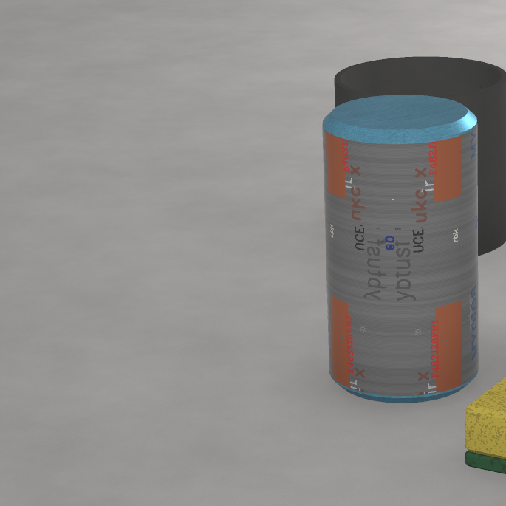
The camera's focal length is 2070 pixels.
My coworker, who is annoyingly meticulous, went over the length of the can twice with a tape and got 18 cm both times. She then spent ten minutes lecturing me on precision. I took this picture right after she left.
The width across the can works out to 9 cm.
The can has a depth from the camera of 117 cm.
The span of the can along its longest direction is 18 cm.
